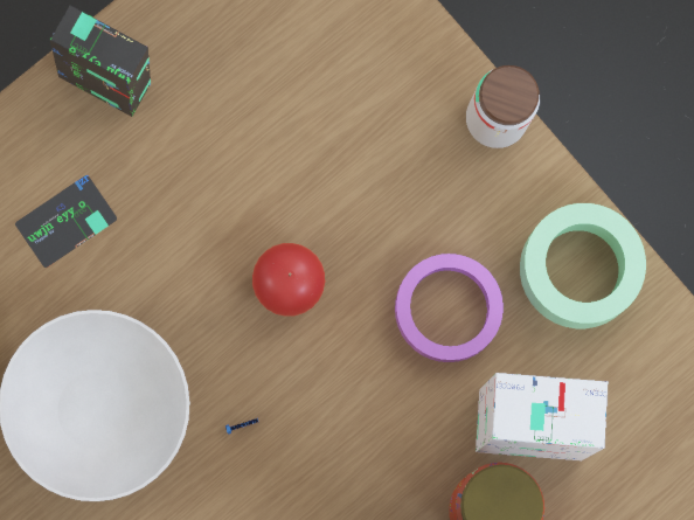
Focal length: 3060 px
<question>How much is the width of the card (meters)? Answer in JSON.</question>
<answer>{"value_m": 0.05}</answer>
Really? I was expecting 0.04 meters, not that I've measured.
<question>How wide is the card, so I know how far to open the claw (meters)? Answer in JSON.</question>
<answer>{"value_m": 0.05}</answer>
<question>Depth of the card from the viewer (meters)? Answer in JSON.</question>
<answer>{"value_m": 2.97}</answer>
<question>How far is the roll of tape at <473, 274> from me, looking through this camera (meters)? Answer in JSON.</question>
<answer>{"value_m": 2.94}</answer>
